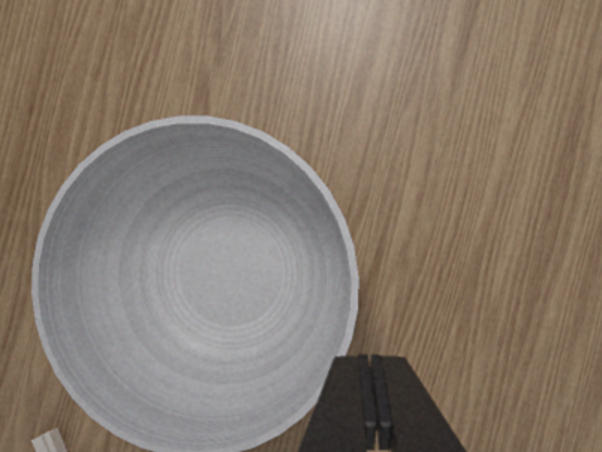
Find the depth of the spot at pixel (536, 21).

22.8 cm

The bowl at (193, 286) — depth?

25.6 cm

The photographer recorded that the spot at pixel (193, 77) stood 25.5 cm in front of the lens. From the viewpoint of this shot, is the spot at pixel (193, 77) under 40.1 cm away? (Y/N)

Y

